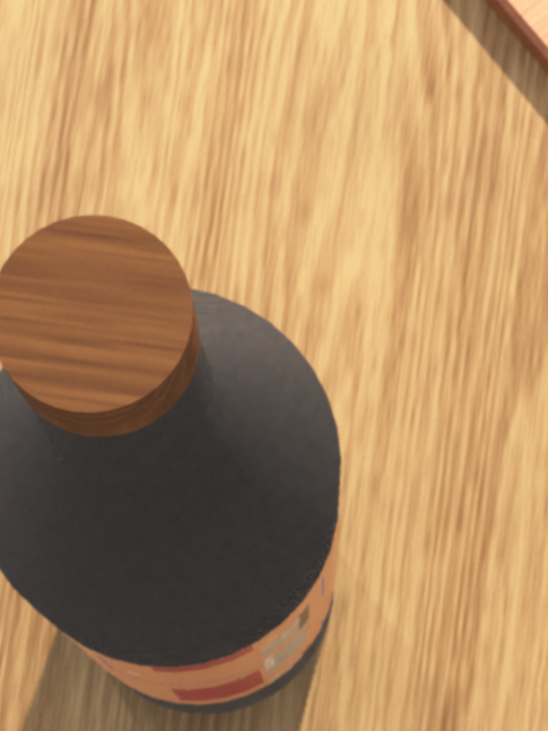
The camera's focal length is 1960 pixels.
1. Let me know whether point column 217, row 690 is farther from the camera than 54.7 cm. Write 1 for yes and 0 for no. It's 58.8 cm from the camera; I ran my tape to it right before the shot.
1
